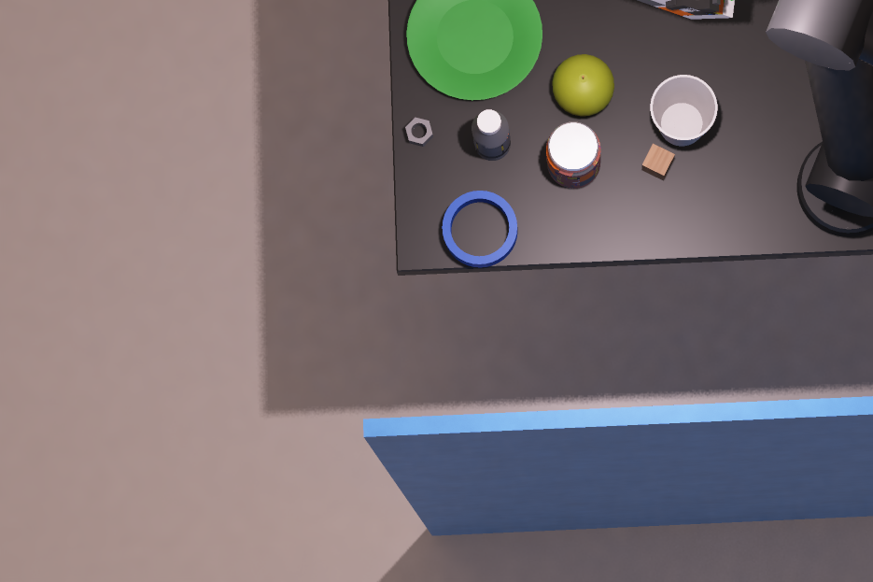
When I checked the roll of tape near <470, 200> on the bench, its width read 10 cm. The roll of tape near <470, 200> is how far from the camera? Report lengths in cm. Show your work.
Physical size = 10.0 cm (from the question)
Edges: (443, 228), (516, 228)
Size in pixels = 516 - 443 = 73 px
Focal length: about 2800 px
Depth = focal length * physical size / size in pixels = 2800 * 10.0 / 73 = 383.6 cm
